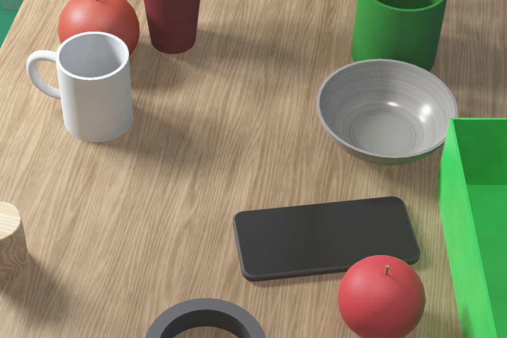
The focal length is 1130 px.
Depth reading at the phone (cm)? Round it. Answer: Approx. 100 centimeters.
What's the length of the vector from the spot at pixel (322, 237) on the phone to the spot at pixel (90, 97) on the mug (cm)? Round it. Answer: Approx. 25 centimeters.
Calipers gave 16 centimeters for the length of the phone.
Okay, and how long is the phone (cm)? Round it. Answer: 16 centimeters.
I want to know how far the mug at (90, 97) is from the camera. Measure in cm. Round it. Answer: Approx. 105 centimeters.
